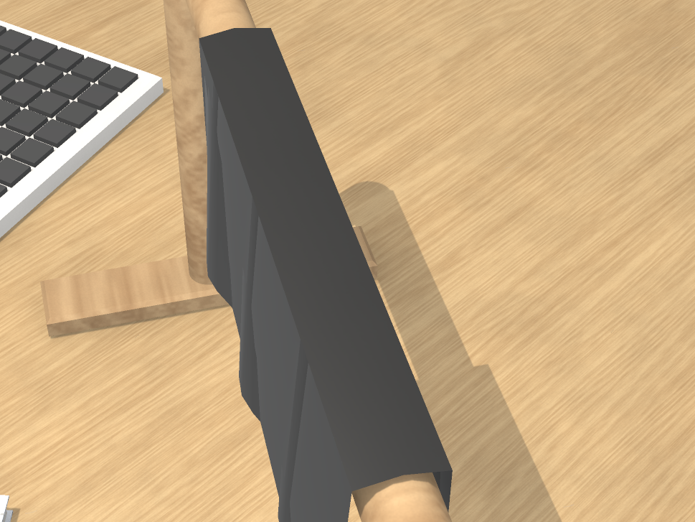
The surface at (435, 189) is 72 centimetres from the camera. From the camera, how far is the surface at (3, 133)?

72 centimetres.

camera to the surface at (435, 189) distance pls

72 centimetres.

